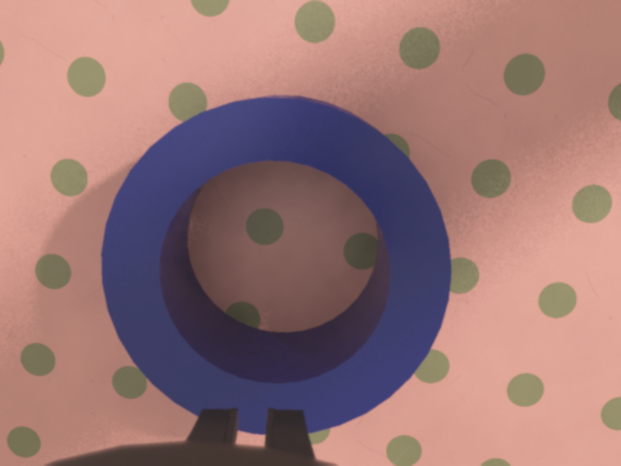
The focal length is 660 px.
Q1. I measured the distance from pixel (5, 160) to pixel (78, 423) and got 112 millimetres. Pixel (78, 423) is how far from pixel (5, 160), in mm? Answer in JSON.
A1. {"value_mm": 112}

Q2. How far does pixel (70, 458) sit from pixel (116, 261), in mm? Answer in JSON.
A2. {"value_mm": 157}

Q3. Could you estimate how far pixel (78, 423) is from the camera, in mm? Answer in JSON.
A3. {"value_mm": 274}

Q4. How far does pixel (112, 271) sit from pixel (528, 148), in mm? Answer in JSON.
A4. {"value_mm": 154}

